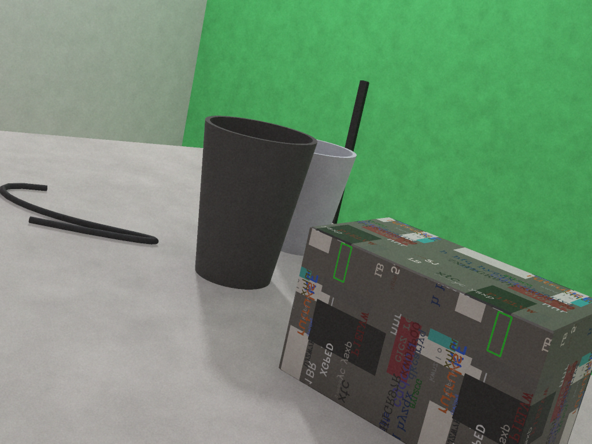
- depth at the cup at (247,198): 49.6 cm.
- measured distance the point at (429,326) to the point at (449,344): 1.2 cm.
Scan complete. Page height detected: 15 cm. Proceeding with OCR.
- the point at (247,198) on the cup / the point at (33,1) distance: 306.8 cm.
